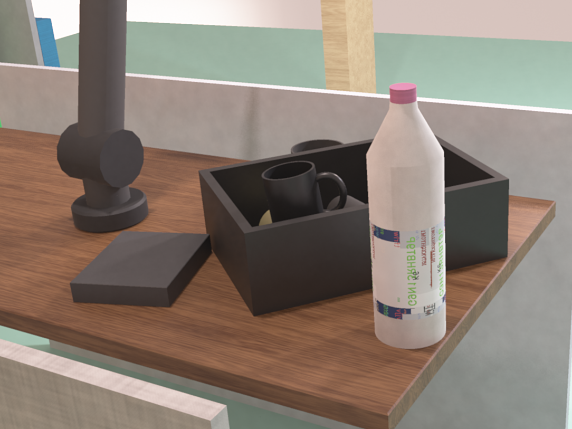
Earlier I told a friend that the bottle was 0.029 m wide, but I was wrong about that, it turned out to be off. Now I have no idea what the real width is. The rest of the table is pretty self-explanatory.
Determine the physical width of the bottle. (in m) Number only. 0.086
